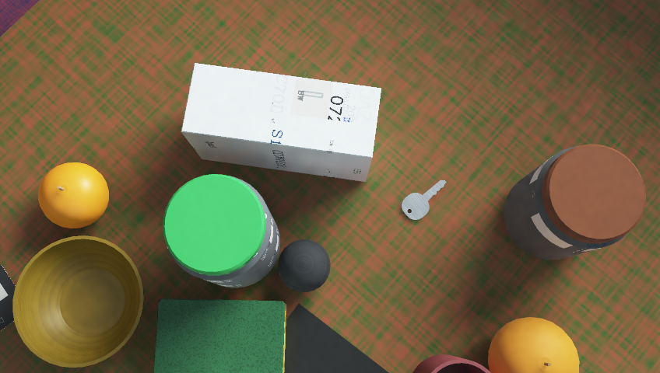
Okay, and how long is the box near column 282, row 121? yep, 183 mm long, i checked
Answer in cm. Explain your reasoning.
Real size = 18.3 cm (your figure)
So the length is 18.3 cm.
